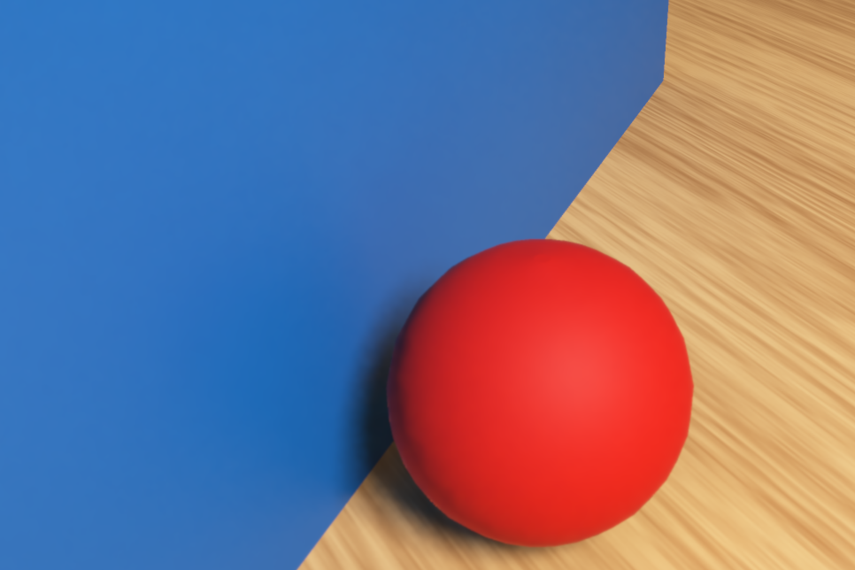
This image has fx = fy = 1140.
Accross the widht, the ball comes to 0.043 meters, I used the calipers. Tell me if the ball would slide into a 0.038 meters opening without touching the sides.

Nope

